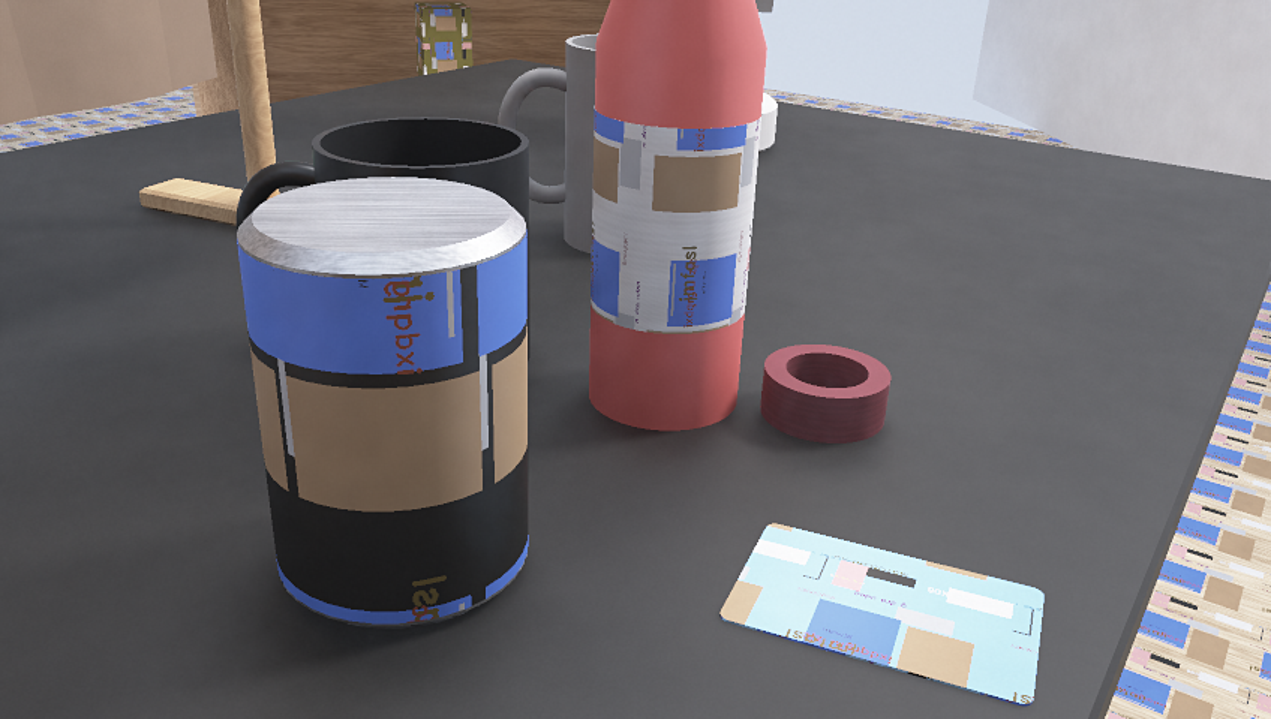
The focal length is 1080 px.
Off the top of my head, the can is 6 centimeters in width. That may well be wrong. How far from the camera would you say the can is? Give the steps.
True size ~ 7.0 cm
Edge pixels: (258, 409), (526, 395)
Size in the image = sqrt((526 - 258)**2 + (409 - 395)**2) = 268 px
Depth = focal length * true size / size in the image = 1080 * 7.0 / 268 = 28.2 cm
